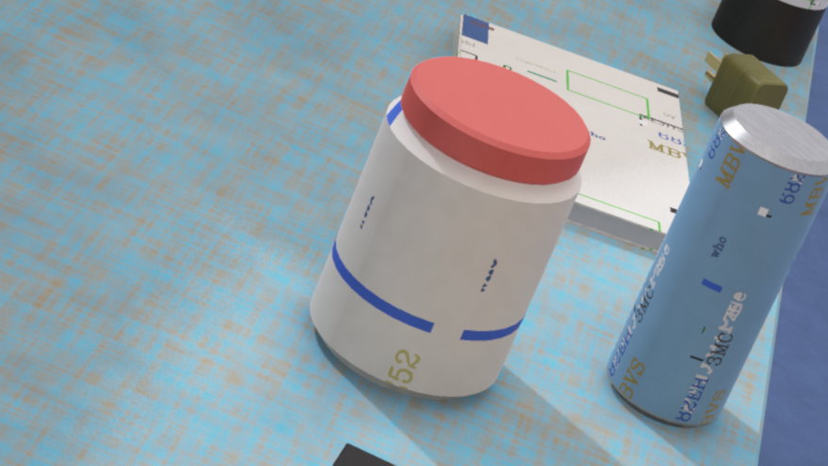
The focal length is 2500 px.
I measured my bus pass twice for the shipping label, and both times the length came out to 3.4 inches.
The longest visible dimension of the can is 5.5 inches.
